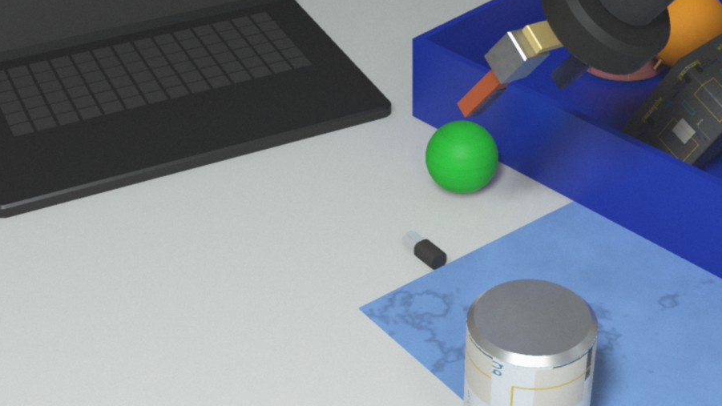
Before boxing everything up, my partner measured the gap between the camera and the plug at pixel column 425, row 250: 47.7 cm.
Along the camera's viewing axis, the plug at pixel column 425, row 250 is 47.7 cm out.
